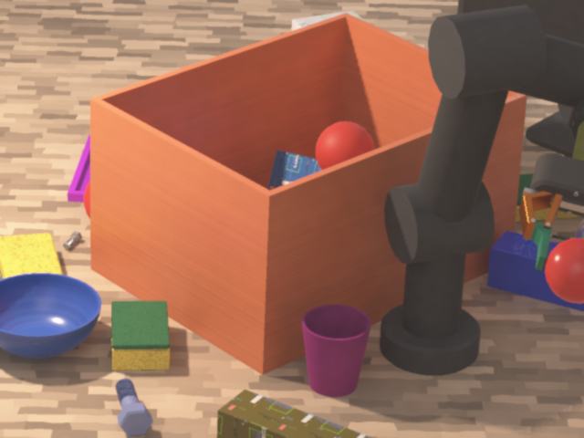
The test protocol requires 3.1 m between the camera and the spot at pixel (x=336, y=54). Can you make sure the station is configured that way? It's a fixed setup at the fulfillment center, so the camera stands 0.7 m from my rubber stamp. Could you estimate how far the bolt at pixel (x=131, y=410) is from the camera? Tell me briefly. Looks like 2.4 m.
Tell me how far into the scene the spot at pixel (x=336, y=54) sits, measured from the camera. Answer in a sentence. The depth is 2.9 m.
